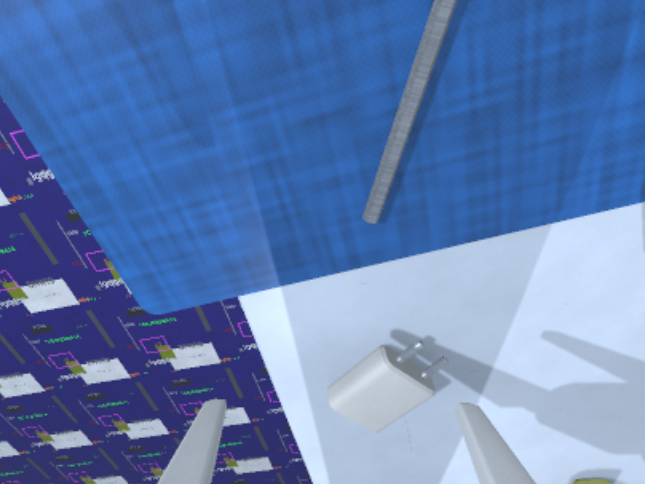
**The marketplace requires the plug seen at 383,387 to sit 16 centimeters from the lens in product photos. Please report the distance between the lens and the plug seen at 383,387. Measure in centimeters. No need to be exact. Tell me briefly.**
Looks like 20 centimeters.

